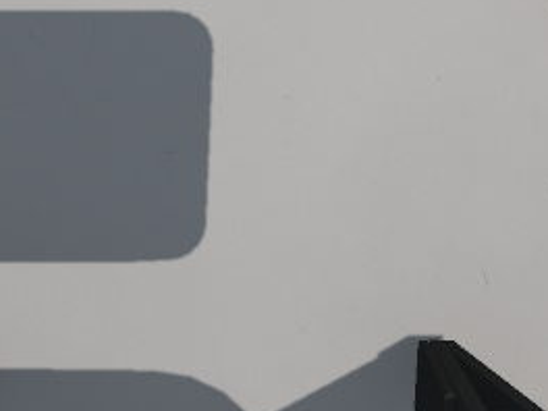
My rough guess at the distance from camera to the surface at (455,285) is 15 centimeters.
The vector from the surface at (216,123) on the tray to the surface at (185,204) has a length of 1.5 centimeters.
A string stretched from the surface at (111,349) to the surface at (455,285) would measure 6 centimeters.
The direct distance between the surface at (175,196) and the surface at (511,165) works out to 5.6 centimeters.
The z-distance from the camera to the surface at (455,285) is 11.6 centimeters.
